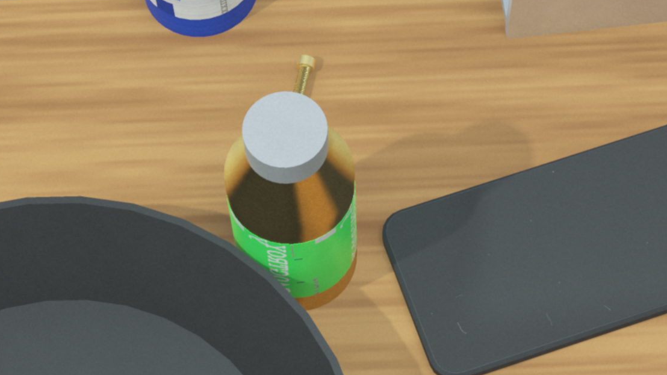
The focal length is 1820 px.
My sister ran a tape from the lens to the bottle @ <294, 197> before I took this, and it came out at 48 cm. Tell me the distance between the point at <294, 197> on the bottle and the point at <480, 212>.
9 cm
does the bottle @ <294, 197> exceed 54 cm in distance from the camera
no
